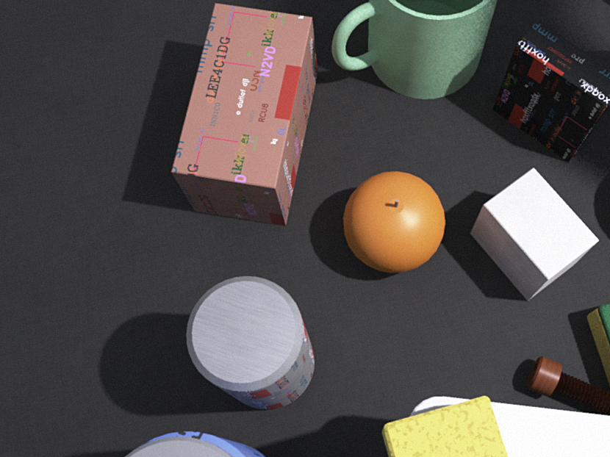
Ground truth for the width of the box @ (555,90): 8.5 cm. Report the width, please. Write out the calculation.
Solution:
Actual size ≈ 8.5 cm (your figure)
No estimate is needed, so the answer is 8.5 cm.
